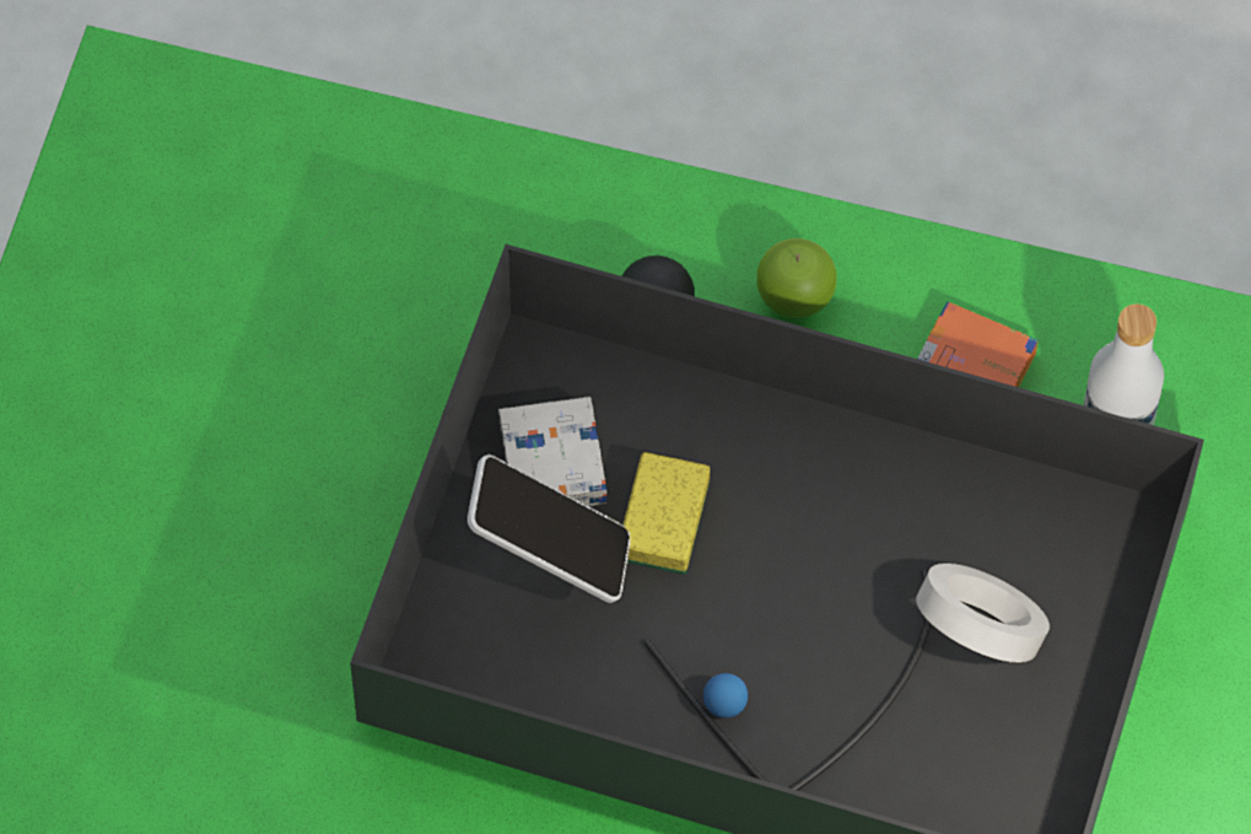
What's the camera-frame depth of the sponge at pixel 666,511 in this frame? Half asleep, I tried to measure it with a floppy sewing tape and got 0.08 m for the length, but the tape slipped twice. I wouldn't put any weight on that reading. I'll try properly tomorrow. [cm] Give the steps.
Actual size ≈ 9.6 cm
Edges: (650, 566), (677, 459)
Size in the image = √((677 − 650)² + (566 − 459)²) = 110 px
Focal length ≈ 5040 px
Distance = focal length × actual size ÷ size in the image = 5040 × 9.6 ÷ 110 = 439.9 cm
